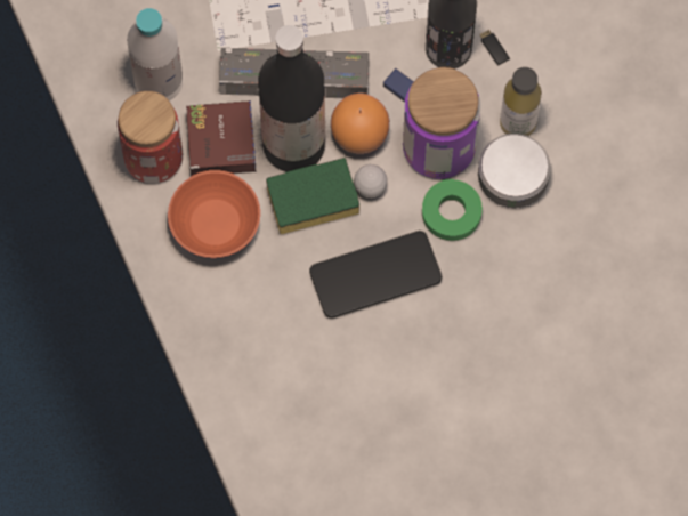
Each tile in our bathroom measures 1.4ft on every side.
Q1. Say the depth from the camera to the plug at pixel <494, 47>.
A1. roughly 10.3ft

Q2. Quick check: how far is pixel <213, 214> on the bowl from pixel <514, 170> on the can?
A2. roughly 1.2ft

